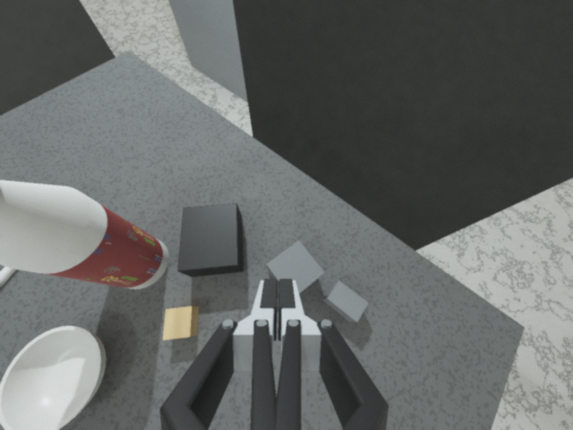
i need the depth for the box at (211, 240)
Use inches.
9.2 inches
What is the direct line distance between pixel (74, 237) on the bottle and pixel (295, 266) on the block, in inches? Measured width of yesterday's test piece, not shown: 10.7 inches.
6.8 inches
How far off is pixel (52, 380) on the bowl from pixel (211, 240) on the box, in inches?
7.7 inches
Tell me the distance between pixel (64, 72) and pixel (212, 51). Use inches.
43.1 inches
